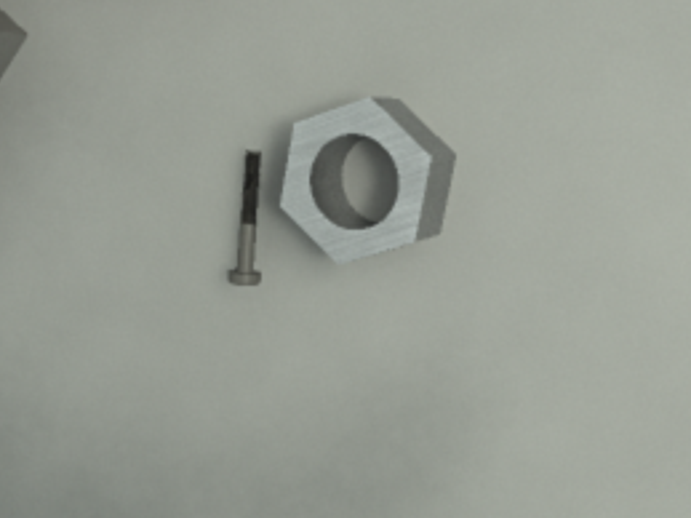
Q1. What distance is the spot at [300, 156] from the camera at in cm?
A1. About 24.9 centimetres

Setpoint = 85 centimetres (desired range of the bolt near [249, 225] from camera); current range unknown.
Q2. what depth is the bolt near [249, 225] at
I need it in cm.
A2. About 26.9 centimetres

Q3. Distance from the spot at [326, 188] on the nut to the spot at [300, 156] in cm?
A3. About 1.1 centimetres

